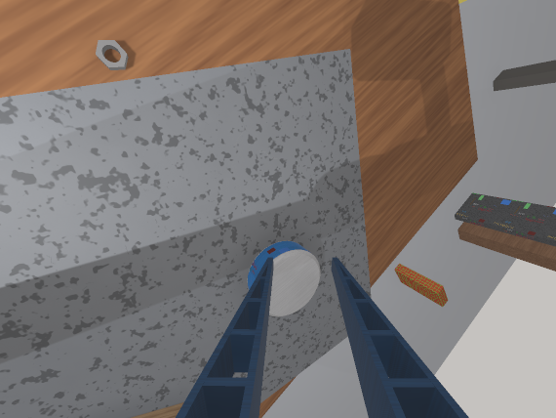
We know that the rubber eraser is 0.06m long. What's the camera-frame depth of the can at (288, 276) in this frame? 0.251m
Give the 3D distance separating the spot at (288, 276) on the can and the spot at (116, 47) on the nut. 0.24m
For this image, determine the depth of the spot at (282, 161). 0.251m
